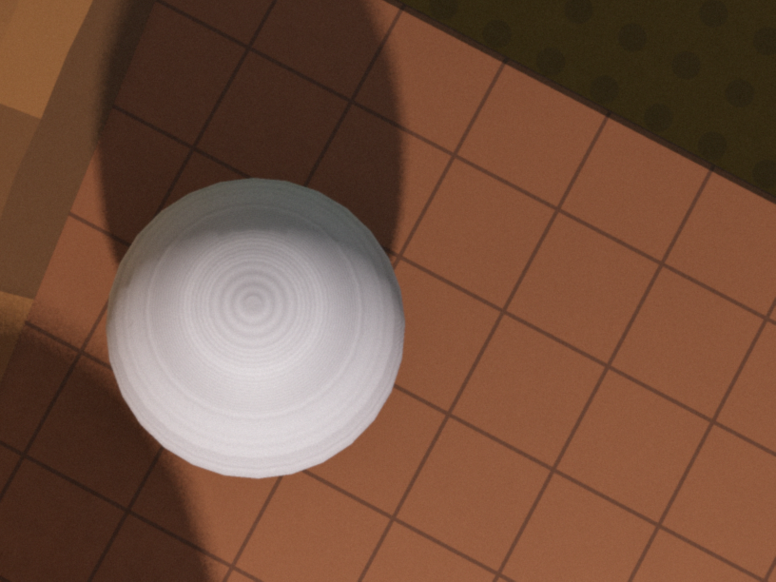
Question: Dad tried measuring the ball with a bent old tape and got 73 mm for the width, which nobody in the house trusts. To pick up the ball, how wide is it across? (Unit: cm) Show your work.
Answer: Distance ≈ 70.5 cm
Edges: (116, 378), (395, 277)
Size in the image = √((395 - 116)² + (378 - 277)²) = 297 px
Focal length ≈ 3760 px
True size = distance × size in the image / focal length = 70.5 × 297 / 3760 = 5.6 cm
